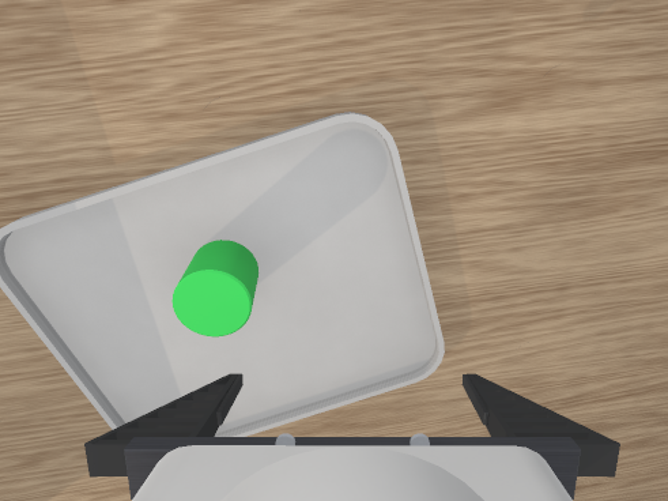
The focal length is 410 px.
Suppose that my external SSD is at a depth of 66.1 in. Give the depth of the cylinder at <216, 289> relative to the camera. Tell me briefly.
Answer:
7.6 in or so.
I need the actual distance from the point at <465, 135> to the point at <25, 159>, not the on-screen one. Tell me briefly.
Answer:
Around 8.6 in, point to point.
